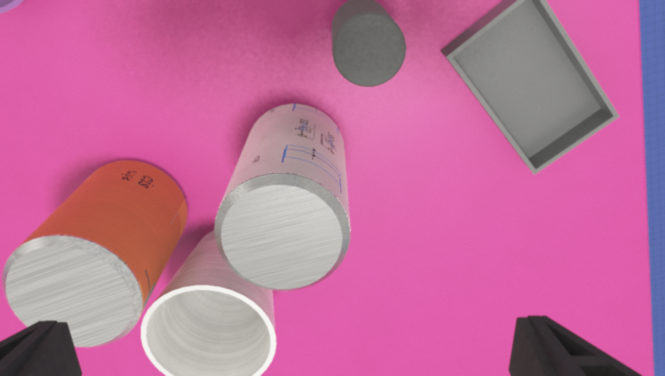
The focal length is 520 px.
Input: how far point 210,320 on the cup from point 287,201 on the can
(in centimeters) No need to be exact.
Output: 18
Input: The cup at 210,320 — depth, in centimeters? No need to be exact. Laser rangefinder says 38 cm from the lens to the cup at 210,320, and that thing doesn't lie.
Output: 38
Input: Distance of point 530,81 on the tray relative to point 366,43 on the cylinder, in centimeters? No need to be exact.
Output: 14
